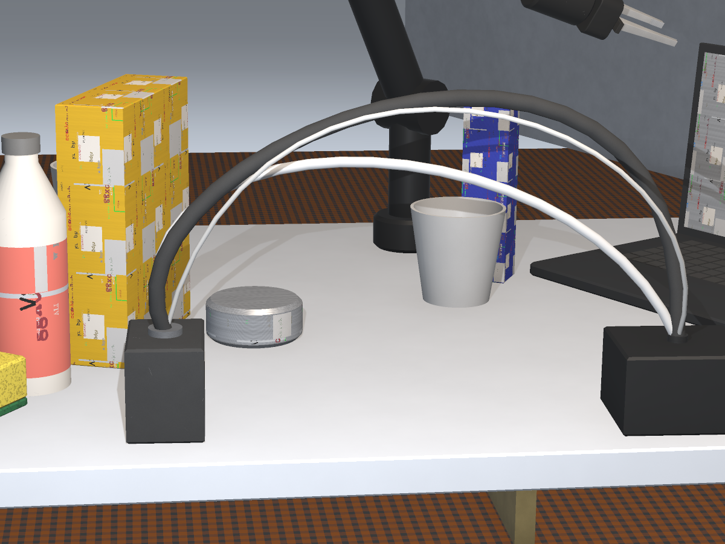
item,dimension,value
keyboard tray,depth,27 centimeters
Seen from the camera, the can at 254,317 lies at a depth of 160 centimeters.
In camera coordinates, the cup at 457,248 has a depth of 172 centimeters.
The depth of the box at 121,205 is 151 centimeters.
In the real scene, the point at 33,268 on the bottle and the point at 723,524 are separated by 191 centimeters, point to point.
